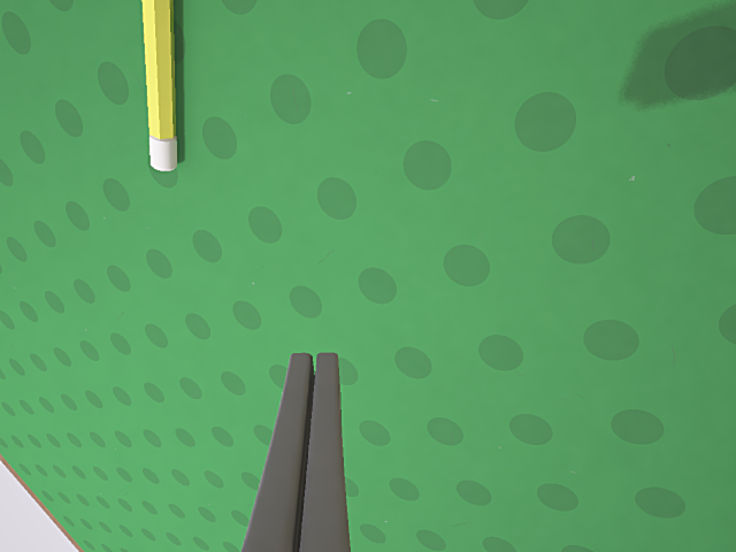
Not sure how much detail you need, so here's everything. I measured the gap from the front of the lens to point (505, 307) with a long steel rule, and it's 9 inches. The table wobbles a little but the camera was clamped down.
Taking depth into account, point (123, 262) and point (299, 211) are 7 inches apart.
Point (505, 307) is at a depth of 9 inches.
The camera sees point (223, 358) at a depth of 14 inches.
